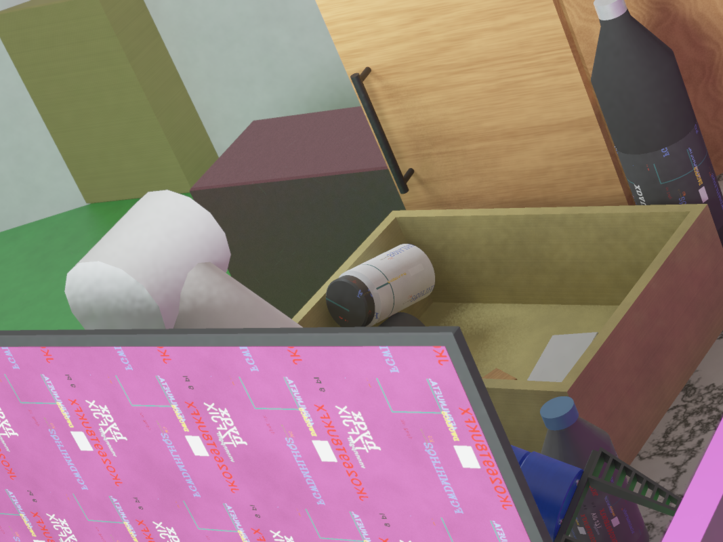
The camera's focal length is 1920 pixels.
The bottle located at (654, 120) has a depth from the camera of 1.92 meters.
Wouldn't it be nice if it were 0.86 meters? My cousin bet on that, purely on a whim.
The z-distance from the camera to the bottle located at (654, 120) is 1.92 meters.
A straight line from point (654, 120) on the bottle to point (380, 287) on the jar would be 0.33 meters long.
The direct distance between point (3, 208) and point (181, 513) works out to 4.07 meters.
